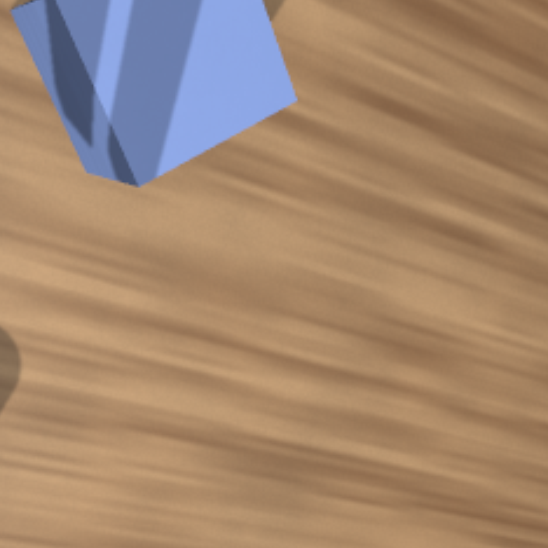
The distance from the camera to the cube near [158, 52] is 18.4 cm.
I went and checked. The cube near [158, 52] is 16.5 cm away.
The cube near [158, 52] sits 16.5 cm from the camera.
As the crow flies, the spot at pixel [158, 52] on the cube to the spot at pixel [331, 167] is 6.9 cm.
